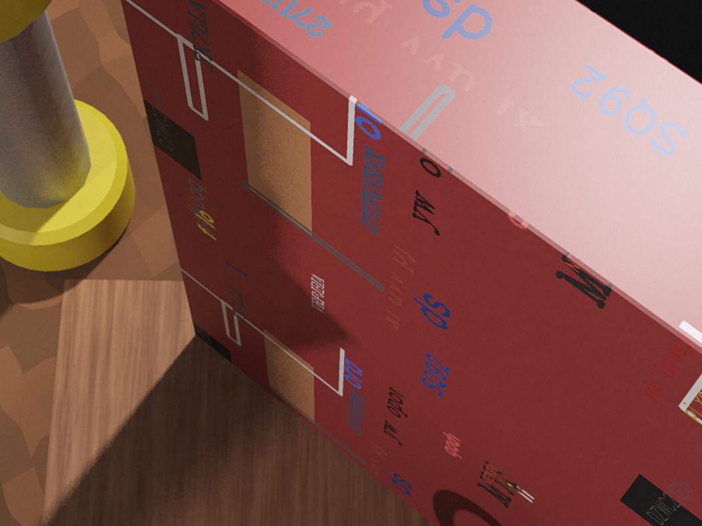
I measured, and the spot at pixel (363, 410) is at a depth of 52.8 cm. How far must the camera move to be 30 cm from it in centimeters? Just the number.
22.8

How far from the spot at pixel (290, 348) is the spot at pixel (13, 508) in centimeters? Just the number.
14.3

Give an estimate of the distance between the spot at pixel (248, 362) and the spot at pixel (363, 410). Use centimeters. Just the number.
7.7

